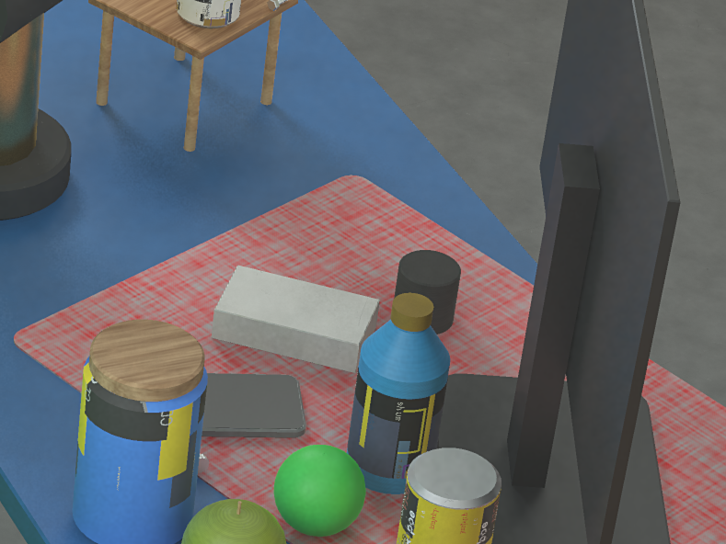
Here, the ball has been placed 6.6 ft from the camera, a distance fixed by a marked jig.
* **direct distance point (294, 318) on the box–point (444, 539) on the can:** 0.9 ft
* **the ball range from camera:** 6.6 ft
